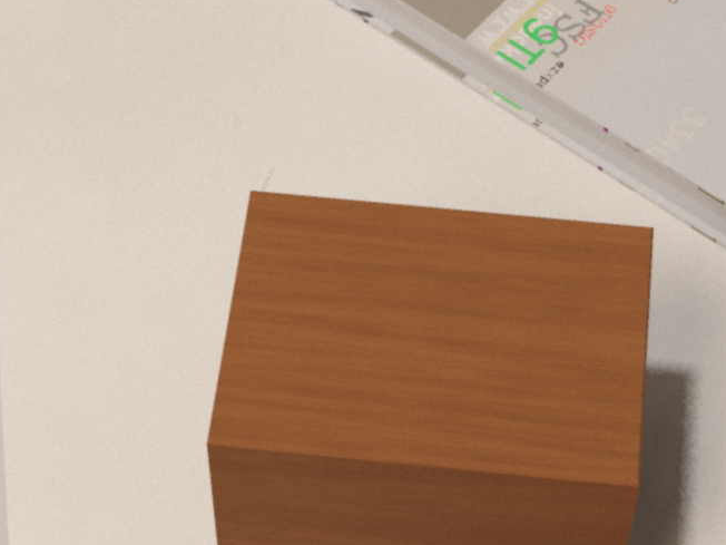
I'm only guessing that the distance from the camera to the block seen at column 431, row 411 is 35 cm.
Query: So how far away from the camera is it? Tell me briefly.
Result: I'd estimate 31.5 cm.
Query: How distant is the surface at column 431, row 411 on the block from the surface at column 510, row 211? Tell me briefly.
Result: The distance is about 8.1 cm.
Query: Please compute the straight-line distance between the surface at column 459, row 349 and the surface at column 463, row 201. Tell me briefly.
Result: 7.3 cm or so.
